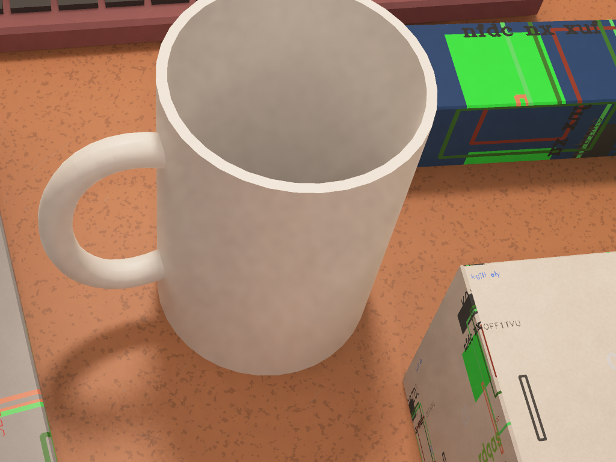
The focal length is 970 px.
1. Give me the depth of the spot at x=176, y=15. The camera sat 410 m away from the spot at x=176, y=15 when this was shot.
That 410 m doesn't fit this picture. I'd estimate 407 mm.
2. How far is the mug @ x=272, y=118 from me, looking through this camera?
338 mm
